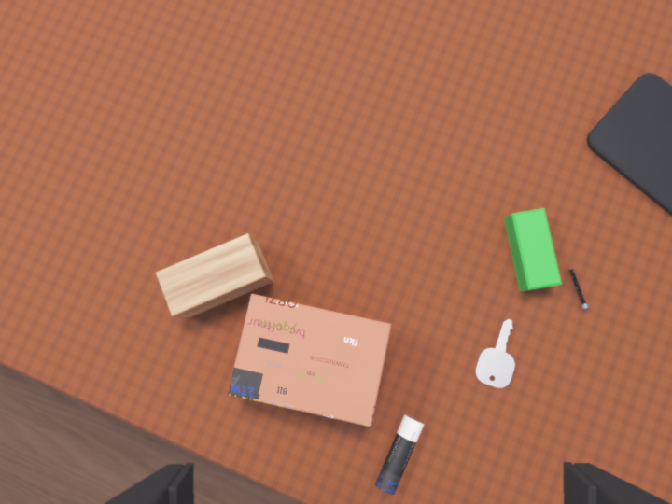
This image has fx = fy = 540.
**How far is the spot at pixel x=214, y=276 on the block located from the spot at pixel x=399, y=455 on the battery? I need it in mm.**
169 millimeters or so.

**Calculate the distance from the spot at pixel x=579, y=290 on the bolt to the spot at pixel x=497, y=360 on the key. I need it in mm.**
Somewhere around 76 millimeters.

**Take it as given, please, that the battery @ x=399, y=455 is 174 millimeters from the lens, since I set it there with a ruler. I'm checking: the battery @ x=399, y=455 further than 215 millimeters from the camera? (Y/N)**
N

